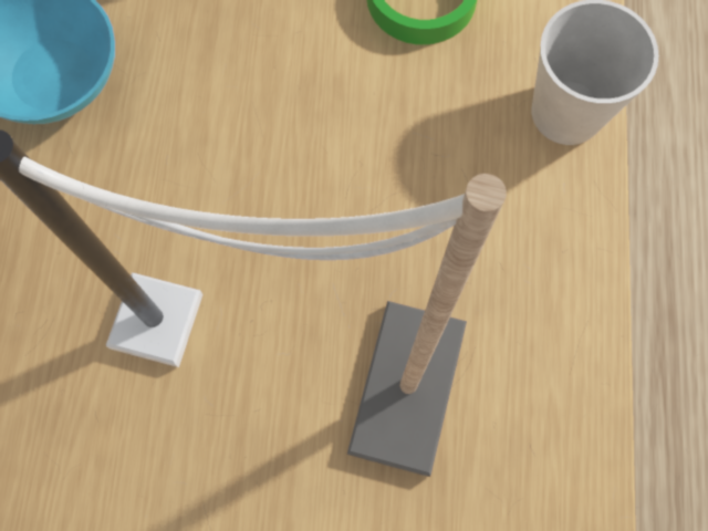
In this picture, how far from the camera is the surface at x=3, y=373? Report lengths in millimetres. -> 623 millimeters
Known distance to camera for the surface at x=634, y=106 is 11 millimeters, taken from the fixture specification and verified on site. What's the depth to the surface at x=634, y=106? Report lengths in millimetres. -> I think there's been a mix-up: it looks like 1640 millimeters, not 11 millimeters.
